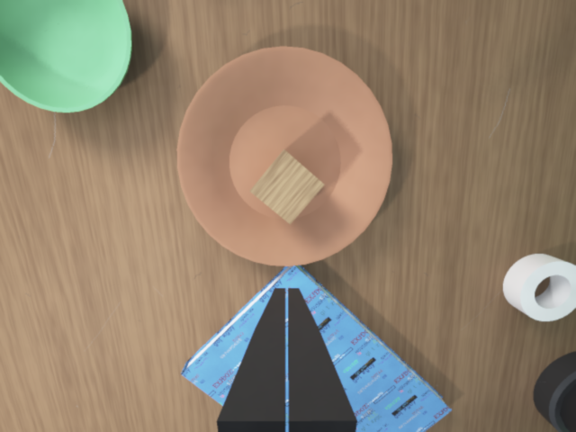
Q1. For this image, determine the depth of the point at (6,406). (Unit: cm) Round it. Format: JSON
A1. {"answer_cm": 27}

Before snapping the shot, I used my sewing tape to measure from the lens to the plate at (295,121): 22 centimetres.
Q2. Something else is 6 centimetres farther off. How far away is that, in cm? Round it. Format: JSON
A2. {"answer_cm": 28}

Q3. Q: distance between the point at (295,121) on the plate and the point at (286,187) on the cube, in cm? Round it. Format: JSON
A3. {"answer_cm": 6}

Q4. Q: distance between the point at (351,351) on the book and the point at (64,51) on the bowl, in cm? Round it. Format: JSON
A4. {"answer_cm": 34}

